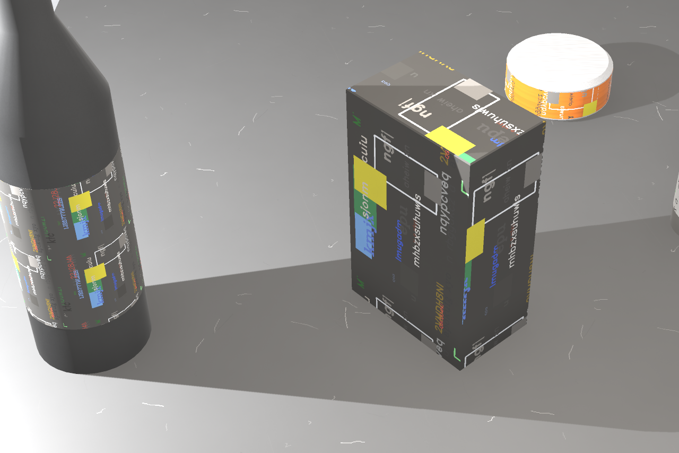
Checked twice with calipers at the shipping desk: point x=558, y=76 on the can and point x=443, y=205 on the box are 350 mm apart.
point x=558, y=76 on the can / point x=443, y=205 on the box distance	350 mm
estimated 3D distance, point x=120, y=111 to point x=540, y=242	425 mm
